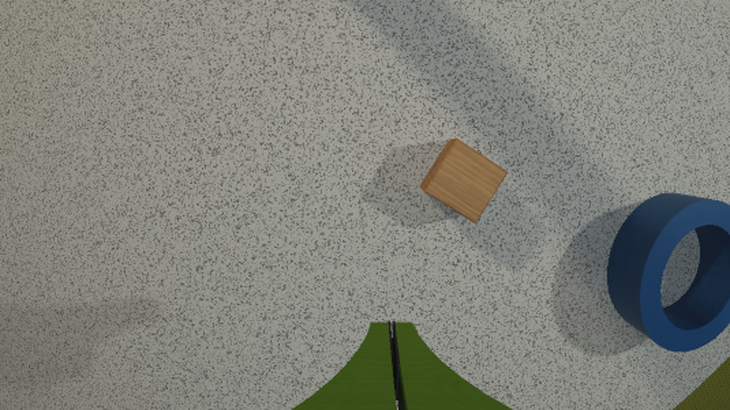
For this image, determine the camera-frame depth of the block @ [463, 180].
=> 248 mm
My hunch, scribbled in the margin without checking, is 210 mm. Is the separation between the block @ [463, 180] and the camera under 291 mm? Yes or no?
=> yes
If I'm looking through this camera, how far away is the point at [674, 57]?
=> 266 mm
